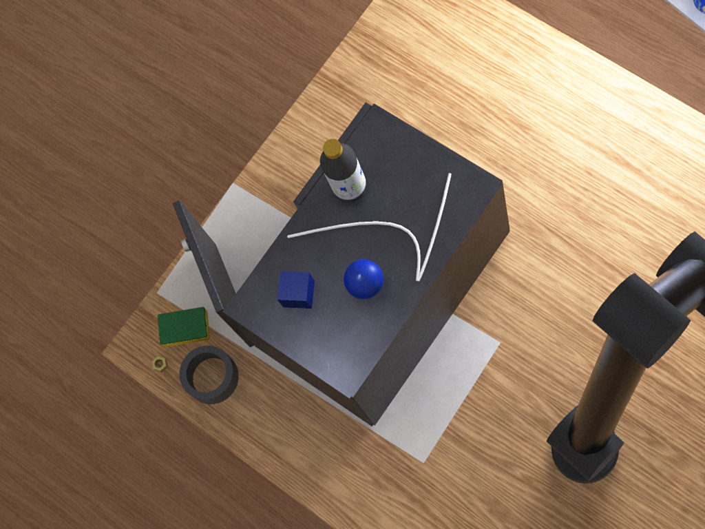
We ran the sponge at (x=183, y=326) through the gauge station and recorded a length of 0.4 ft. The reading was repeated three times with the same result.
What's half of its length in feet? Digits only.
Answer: 0.2
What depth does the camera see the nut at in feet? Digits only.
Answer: 10.9
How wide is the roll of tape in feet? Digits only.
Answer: 0.5
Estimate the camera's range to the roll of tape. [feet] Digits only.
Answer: 10.8
